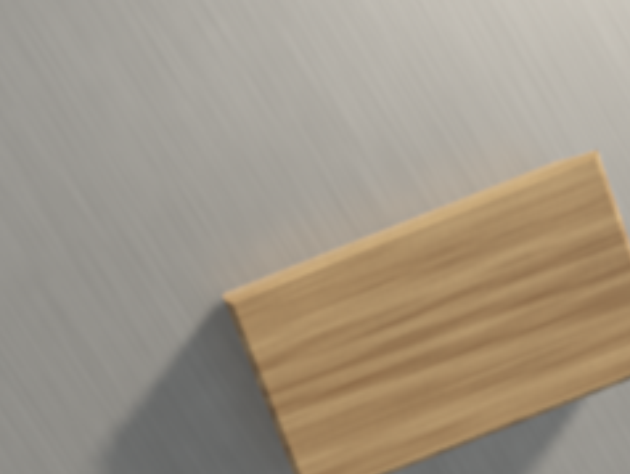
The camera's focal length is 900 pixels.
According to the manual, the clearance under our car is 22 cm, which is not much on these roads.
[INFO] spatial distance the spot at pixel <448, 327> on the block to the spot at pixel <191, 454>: 5.4 cm
